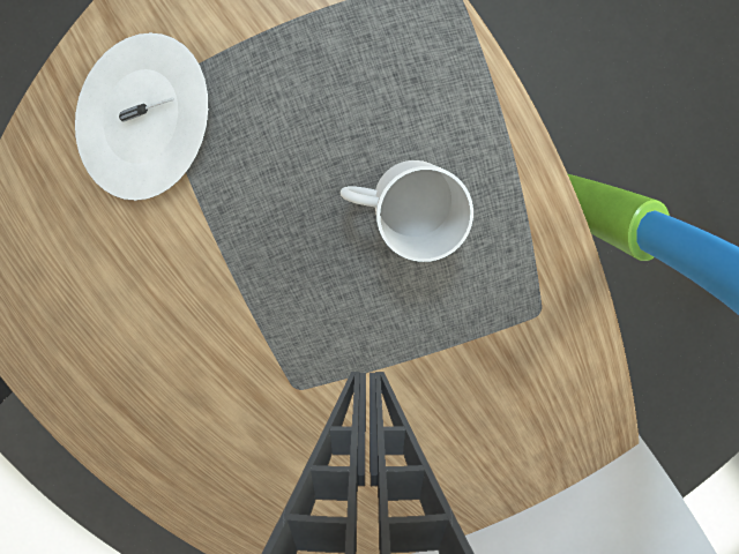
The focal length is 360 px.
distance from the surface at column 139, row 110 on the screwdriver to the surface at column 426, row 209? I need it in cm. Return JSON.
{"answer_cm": 36.3}

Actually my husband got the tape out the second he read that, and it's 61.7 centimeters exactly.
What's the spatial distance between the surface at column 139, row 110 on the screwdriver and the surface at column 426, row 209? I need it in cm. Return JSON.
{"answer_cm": 61.7}

